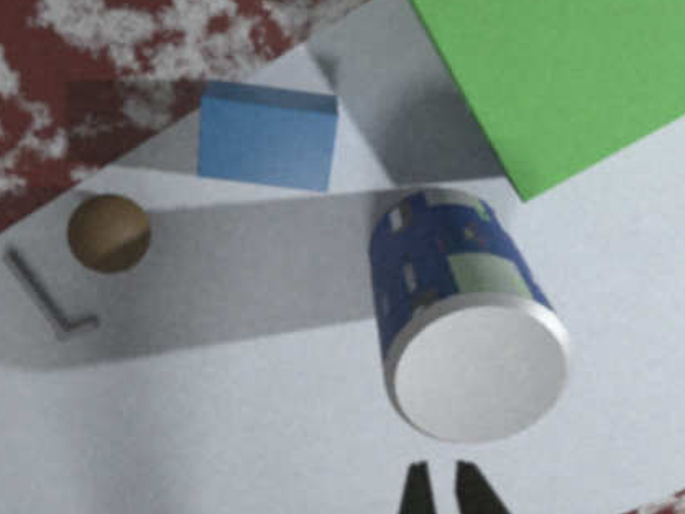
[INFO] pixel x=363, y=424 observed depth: 409 millimetres.
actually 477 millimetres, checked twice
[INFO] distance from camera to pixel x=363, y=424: 477 millimetres.
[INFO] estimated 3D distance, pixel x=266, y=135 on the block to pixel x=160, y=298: 149 millimetres.
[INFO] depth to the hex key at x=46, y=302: 414 millimetres.
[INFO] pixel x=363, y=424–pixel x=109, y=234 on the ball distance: 230 millimetres.
